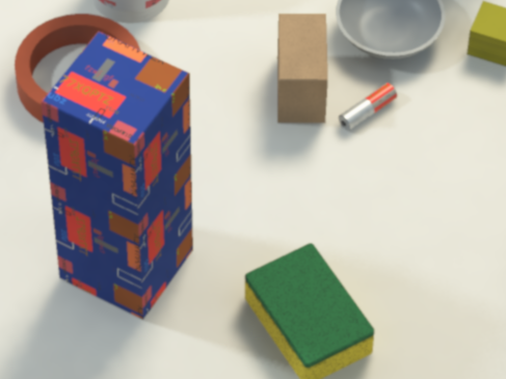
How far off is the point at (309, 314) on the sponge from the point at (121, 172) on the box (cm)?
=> The direct distance between the point at (121, 172) on the box and the point at (309, 314) on the sponge works out to 19 cm.
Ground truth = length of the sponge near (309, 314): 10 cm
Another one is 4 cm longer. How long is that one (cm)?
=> That would be 14 cm.
